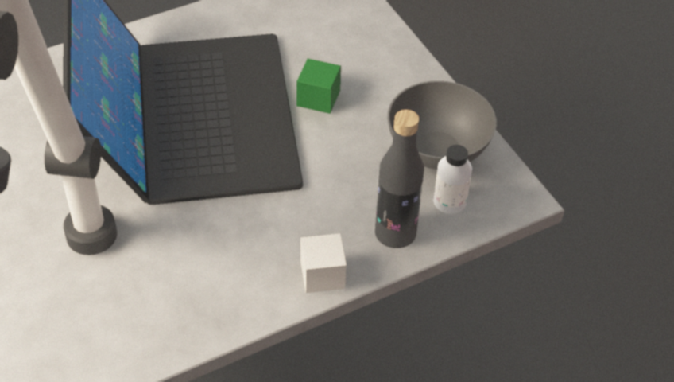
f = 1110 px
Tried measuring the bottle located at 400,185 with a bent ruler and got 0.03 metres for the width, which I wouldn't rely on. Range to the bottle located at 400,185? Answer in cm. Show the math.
True size ≈ 5.8 cm
Opposite edges: (378, 177), (422, 180)
Size in pixels = √((422 - 378)² + (180 - 177)²) = 44 px
Depth = focal length × true size / size in pixels = 1110 × 5.8 / 44 = 146.3 cm
